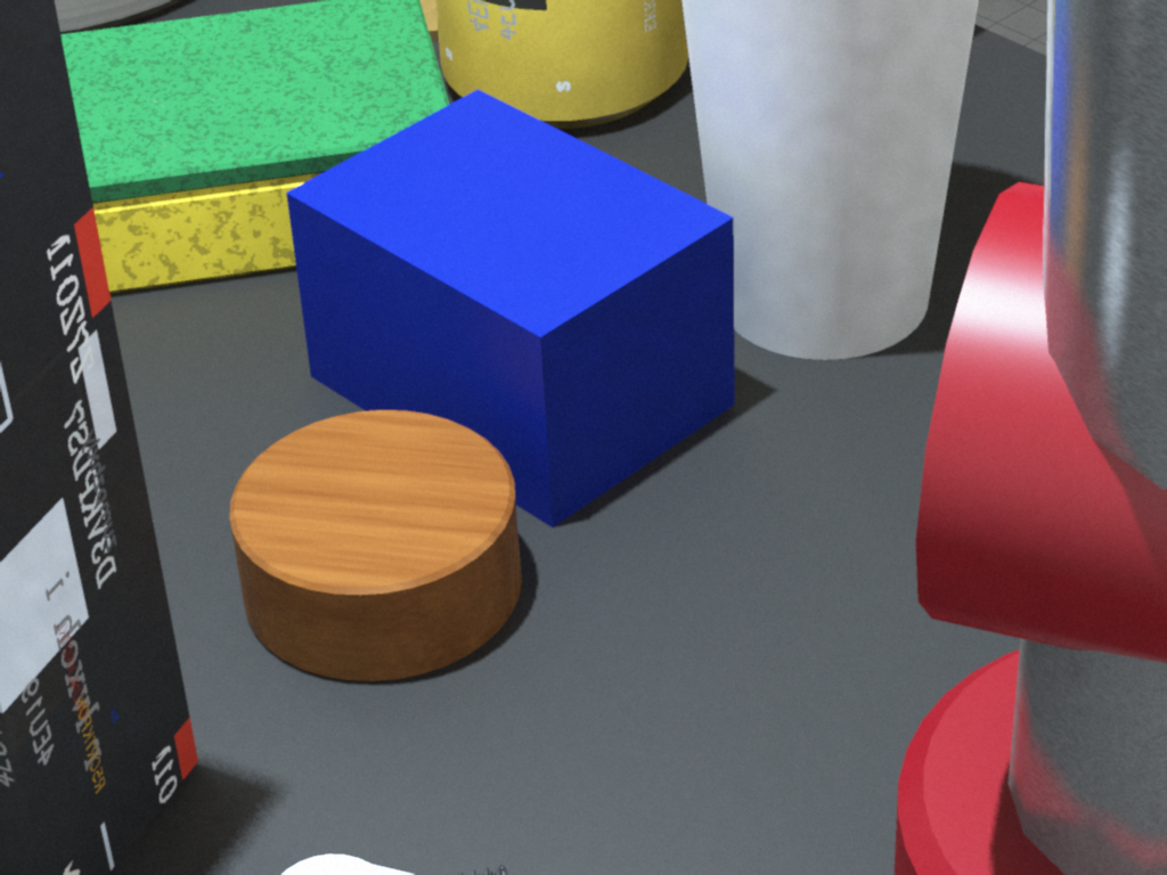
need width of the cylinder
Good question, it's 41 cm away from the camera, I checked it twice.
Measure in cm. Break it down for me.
Distance = 41.0 cm (as stated)
Opposite edges: (236, 556), (517, 534)
Size in pixels = √((517 − 236)² + (556 − 534)²) = 282 px
Focal length ≈ 2610 px
Actual size = distance × size in pixels / focal length = 41.0 × 282 / 2610 = 4.4 cm
